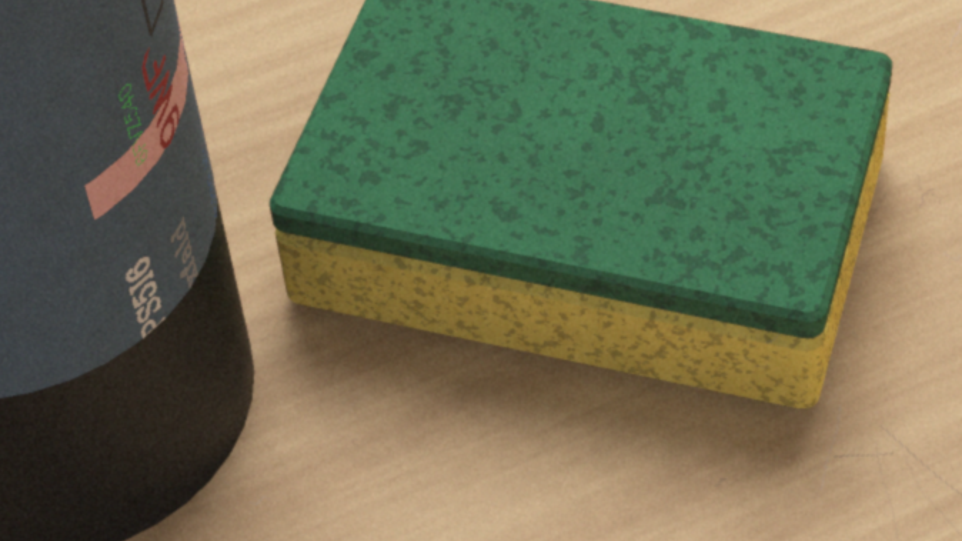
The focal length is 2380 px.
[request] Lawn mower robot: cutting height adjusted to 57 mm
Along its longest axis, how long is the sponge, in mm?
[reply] 87 mm.
